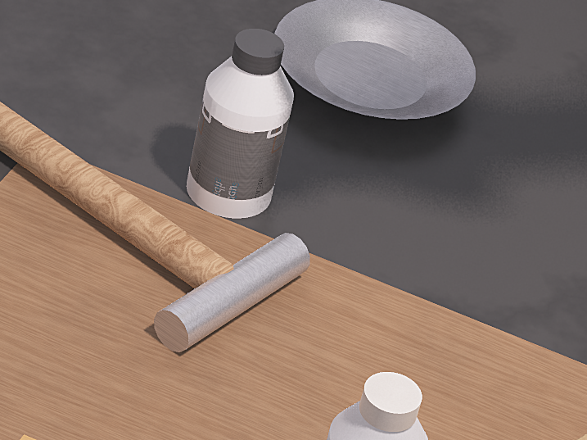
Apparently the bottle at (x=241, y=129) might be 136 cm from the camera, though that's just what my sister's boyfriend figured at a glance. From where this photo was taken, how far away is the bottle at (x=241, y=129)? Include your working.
Physical size ≈ 5.3 cm
Edges: (200, 114), (286, 132)
Apparent size = sqrt((286 - 200)^2 + (132 - 114)^2) = 88 px
Focal length ≈ 2230 px
Distance = focal length * physical size / apparent size = 2230 * 5.3 / 88 = 134.3 cm
